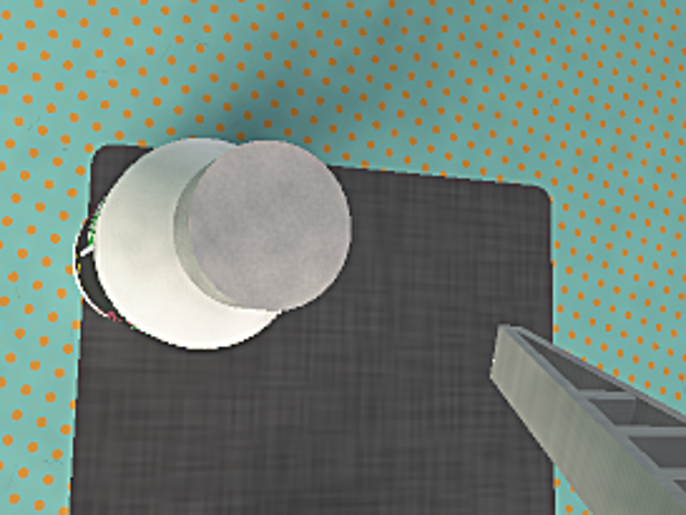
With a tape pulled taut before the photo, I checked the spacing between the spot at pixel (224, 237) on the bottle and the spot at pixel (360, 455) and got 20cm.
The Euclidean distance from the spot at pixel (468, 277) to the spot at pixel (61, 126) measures 19.1cm.
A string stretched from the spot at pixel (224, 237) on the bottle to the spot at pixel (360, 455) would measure 20cm.
